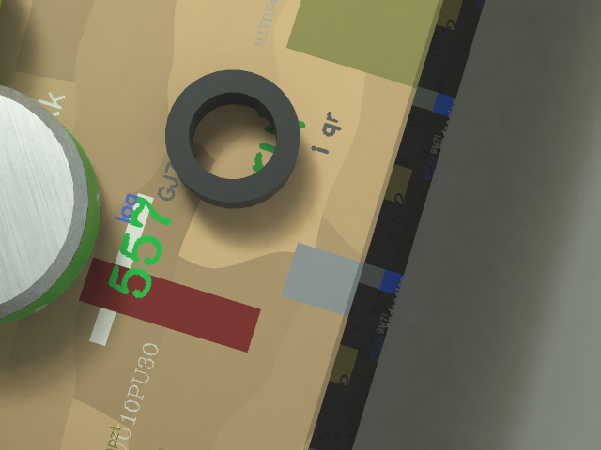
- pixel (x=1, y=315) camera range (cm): 33.5
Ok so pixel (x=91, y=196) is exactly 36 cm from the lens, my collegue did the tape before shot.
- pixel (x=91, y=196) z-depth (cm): 36
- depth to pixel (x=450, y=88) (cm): 134.3
